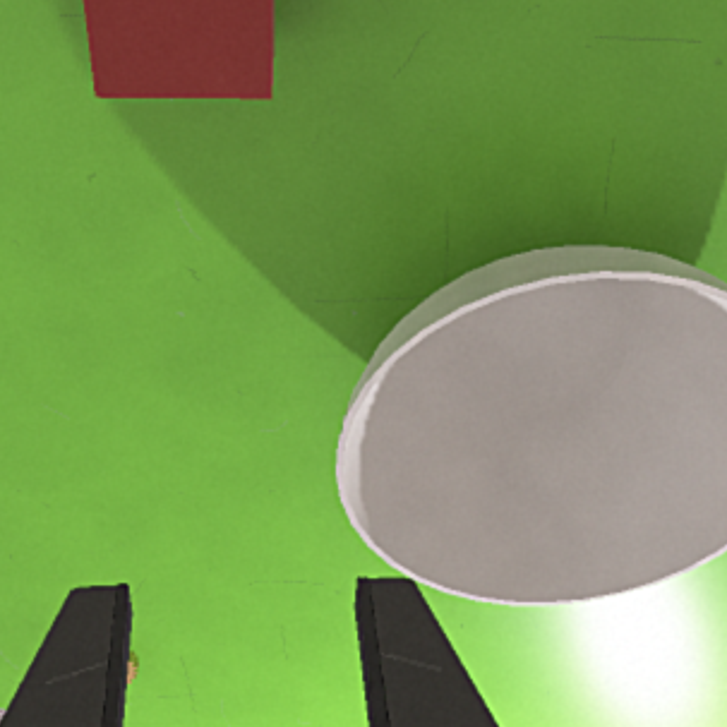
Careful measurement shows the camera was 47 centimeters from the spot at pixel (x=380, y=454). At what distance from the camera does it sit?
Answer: 47 centimeters
